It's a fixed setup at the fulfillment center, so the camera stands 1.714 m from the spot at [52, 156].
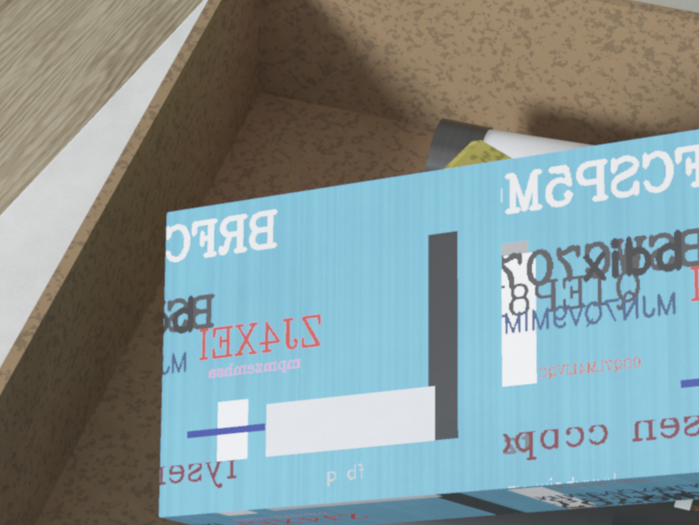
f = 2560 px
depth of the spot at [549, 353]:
0.504 m.
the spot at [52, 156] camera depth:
1.714 m.
